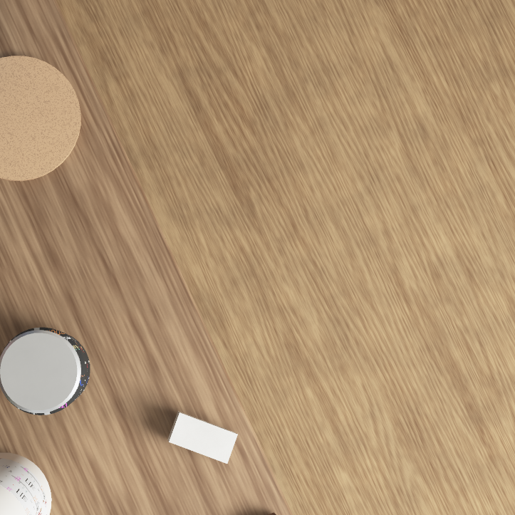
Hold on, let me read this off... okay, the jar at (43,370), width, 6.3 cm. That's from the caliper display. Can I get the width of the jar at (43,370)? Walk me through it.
Actual size ≈ 6.3 cm (as stated)
There's nothing to calculate: the width is 6.3 cm.
